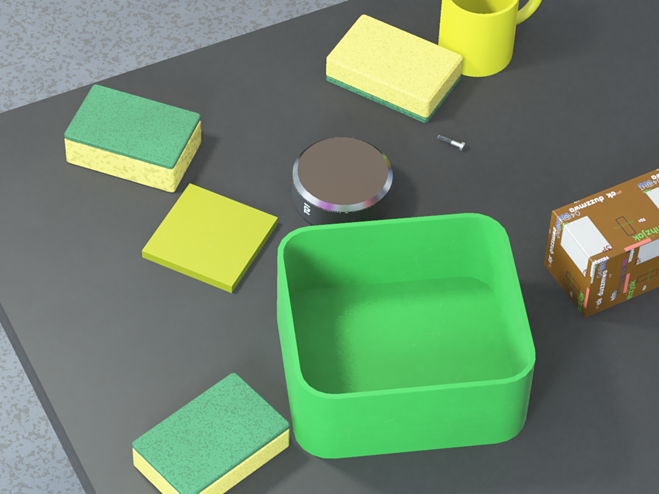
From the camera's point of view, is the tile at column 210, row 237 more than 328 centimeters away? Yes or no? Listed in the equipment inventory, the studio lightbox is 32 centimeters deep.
No

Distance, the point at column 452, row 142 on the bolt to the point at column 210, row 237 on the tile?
They're about 24 centimeters apart.

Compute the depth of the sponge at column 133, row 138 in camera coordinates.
About 193 centimeters.

